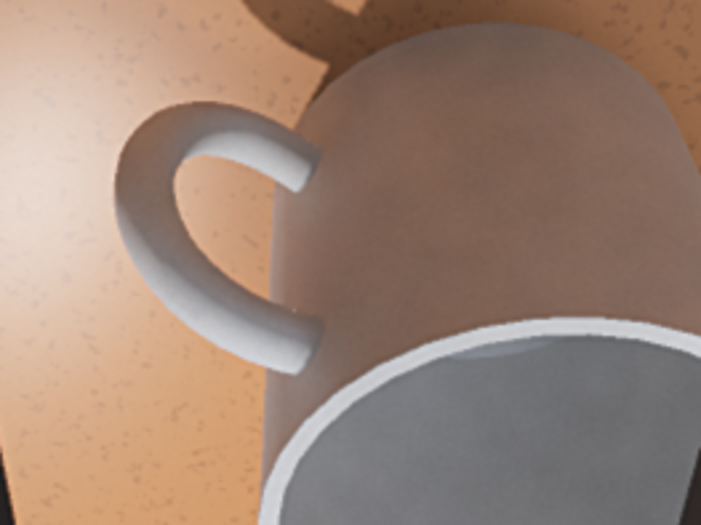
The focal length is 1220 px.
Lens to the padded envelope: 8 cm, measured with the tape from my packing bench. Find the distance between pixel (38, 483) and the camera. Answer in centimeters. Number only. 32.1
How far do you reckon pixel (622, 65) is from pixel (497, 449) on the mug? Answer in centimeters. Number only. 8.7
